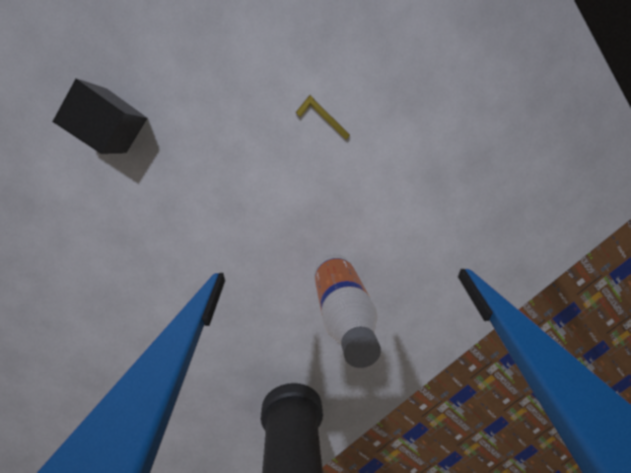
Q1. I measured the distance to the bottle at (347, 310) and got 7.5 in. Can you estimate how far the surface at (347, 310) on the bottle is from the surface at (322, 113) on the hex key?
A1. 6.1 in.

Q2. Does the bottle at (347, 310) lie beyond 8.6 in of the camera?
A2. No.

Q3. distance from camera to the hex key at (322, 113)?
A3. 9.3 in.

